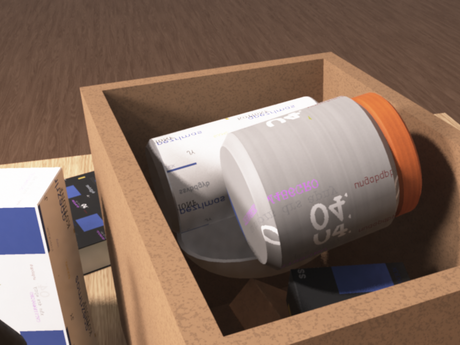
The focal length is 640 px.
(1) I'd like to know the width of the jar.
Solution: 8 centimeters
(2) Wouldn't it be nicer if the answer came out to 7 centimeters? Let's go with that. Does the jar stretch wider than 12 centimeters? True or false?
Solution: false
